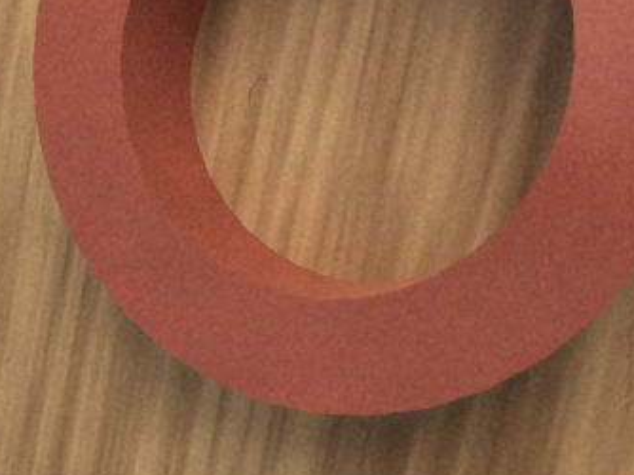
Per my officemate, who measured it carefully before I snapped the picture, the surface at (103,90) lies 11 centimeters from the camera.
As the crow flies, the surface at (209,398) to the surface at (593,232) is 7 centimeters.
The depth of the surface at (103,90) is 11 centimeters.
